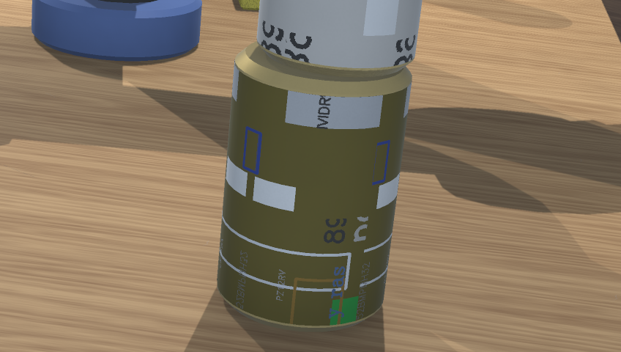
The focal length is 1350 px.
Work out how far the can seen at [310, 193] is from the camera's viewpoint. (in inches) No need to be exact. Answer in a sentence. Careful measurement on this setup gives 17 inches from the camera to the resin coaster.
Measured from the camera, the can seen at [310, 193] is 21 inches away.
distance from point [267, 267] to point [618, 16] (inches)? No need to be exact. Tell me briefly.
Straight-line distance, point [267, 267] to point [618, 16]: 76 inches.
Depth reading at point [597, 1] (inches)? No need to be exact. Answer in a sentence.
The distance between the lens and point [597, 1] is 49 inches.
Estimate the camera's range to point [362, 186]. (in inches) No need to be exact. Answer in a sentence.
Point [362, 186] is at a depth of 21 inches.
